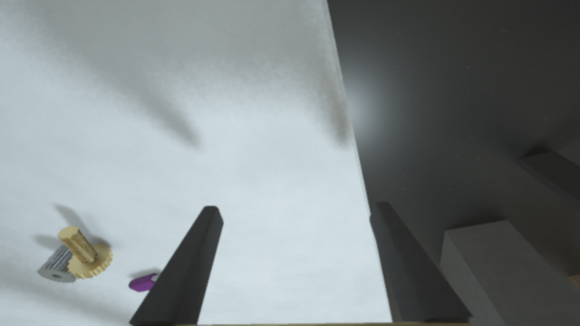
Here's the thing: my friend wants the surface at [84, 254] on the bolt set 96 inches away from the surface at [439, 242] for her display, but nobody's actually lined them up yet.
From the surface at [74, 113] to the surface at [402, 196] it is 51 inches.
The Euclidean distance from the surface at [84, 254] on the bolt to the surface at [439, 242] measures 70.8 inches.
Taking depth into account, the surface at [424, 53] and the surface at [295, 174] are 33.3 inches apart.
